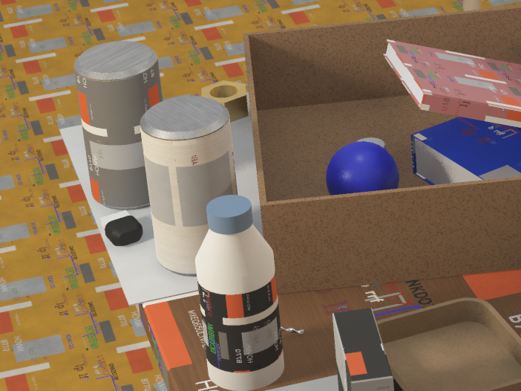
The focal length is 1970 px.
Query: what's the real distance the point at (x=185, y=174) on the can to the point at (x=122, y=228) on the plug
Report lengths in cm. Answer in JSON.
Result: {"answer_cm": 11}
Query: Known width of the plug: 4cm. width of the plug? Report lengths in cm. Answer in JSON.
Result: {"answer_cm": 4}
